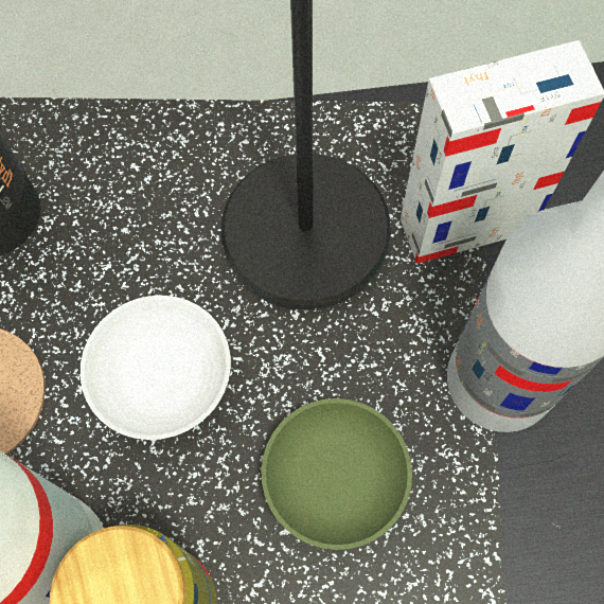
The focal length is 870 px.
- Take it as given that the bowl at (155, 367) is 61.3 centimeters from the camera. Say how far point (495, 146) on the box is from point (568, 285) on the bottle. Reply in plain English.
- As the crow flies, point (495, 146) on the box to point (568, 285) on the bottle is 13.5 centimeters.
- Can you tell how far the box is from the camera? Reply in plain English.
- The box has a depth from the camera of 50.8 centimeters.
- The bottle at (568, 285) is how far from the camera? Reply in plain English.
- The camera is separated from the bottle at (568, 285) by 40.1 centimeters.
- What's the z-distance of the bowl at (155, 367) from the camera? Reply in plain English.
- Relative to the camera, the bowl at (155, 367) sits at a depth of 61.3 centimeters.
